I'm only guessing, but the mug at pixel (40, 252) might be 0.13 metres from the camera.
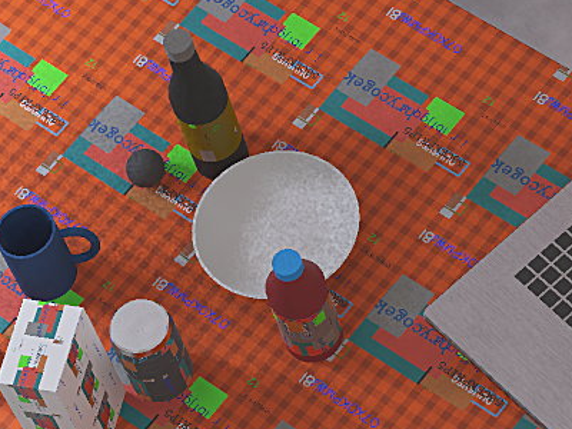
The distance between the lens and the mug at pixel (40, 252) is 2.95 metres.
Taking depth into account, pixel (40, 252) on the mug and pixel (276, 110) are 0.32 metres apart.
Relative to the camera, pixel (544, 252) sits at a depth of 2.94 metres.
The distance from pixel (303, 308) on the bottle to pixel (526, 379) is 0.24 metres.
